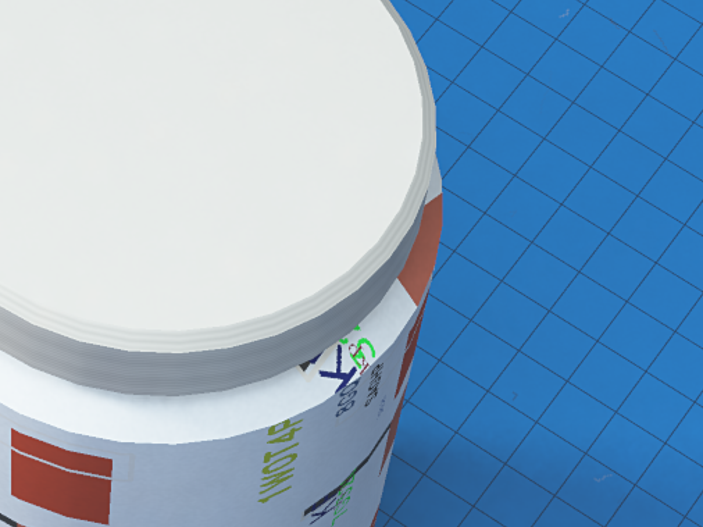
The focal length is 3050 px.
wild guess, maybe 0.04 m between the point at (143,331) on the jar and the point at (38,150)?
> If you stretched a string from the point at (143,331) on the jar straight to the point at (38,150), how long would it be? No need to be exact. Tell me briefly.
About 0.03 m.
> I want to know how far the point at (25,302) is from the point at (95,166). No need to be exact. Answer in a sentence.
That's roughly 0.02 m.
